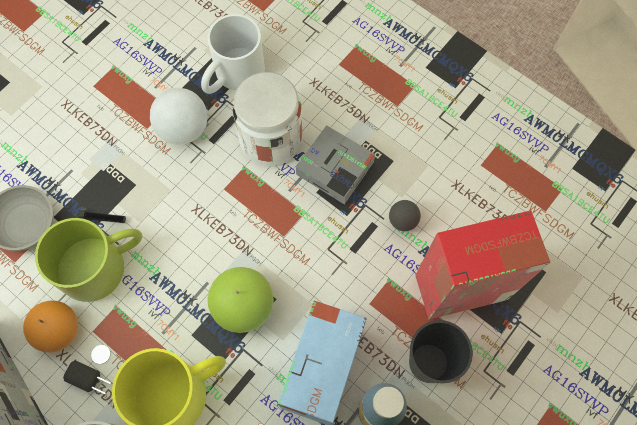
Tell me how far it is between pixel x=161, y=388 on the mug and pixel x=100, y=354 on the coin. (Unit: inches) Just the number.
3.4
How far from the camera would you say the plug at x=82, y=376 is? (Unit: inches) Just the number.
33.3
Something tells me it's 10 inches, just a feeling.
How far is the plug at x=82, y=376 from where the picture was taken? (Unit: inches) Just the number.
33.3
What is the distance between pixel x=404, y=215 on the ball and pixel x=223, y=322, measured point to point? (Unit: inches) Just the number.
10.1
